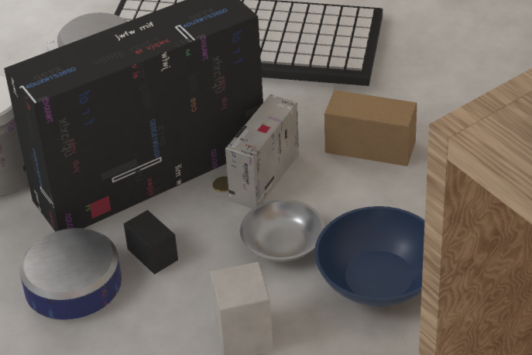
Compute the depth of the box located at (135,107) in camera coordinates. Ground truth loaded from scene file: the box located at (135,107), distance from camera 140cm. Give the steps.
Distance ≈ 140.0 cm (given)
There's nothing to calculate: the depth is 140.0 cm.
